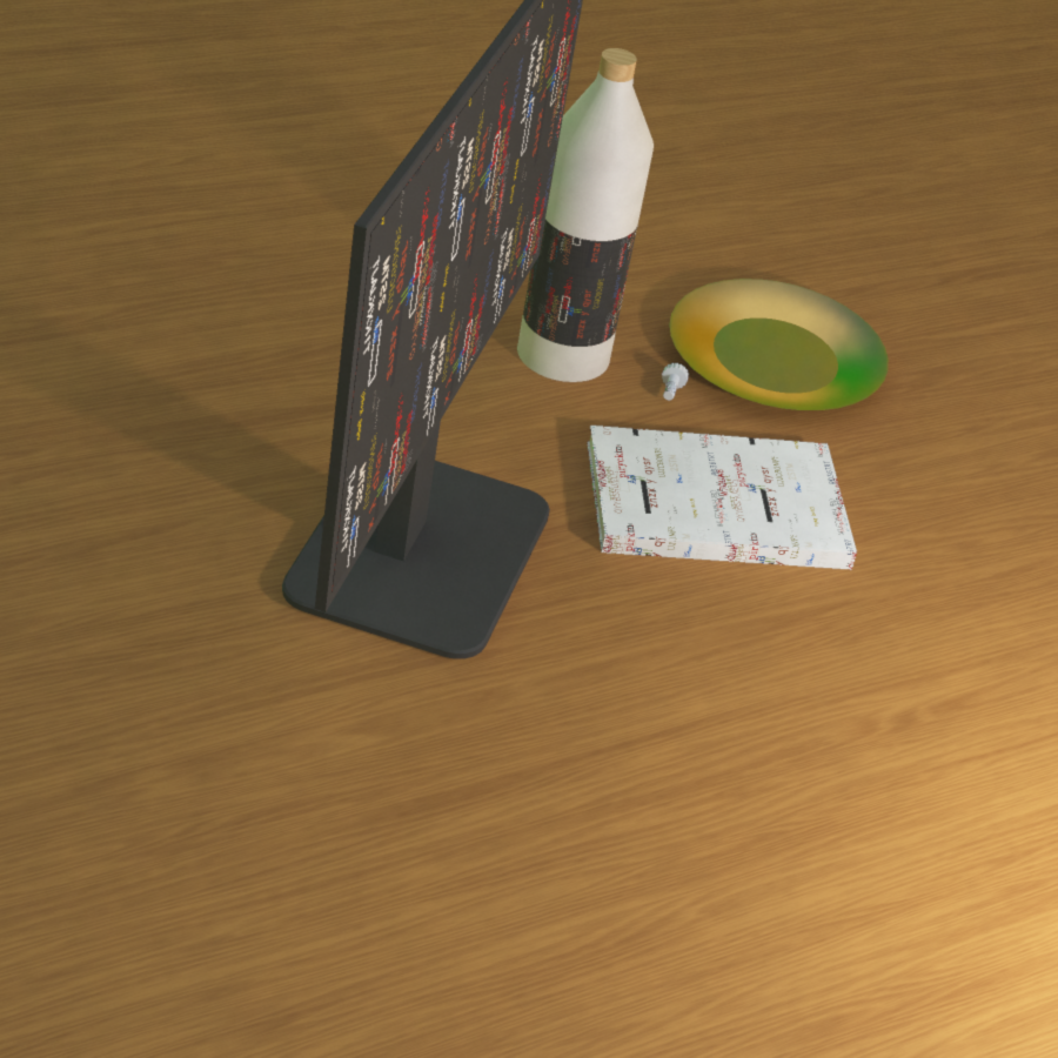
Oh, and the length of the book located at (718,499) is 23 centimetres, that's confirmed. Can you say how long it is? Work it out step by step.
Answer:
Real size ≈ 23.0 cm (from the question)
Answer: 23.0 cm
